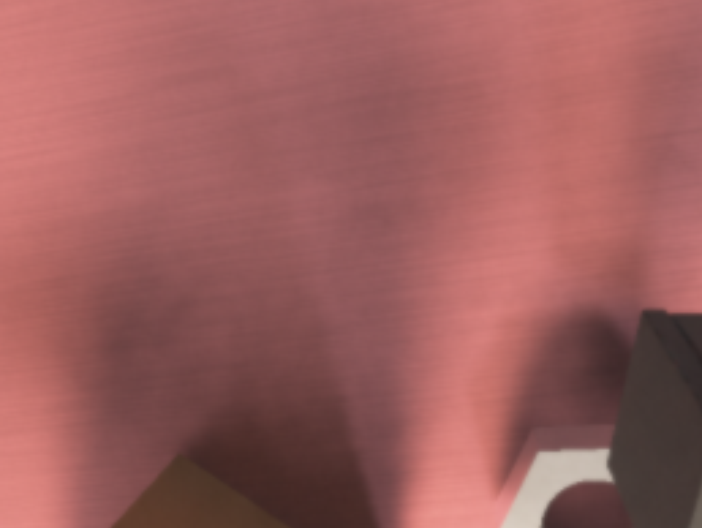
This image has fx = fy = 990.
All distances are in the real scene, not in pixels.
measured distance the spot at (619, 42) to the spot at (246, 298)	4.6 cm.
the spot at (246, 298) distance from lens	10.8 cm.
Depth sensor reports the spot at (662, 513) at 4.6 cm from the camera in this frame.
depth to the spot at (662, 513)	4.6 cm.
